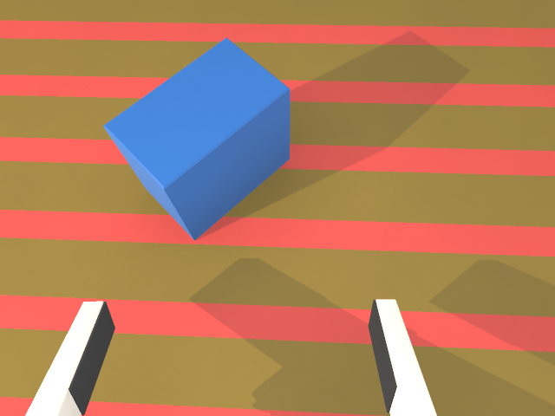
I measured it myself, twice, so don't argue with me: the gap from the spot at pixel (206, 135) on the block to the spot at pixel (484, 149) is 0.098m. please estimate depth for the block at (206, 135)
Depth: 0.109m.

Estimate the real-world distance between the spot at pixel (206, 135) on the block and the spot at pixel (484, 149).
That's given as 0.098m.

